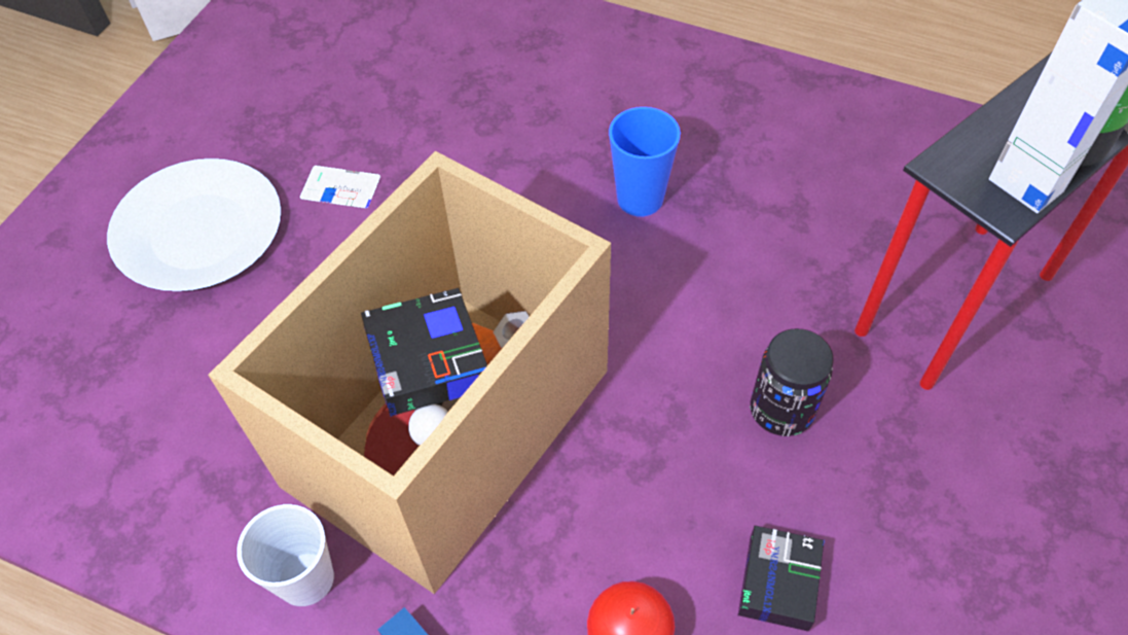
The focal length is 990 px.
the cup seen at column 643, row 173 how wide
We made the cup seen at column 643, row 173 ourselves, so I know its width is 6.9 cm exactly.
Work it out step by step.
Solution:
True size = 6.9 cm (your figure)
No estimate is needed, so the answer is 6.9 cm.
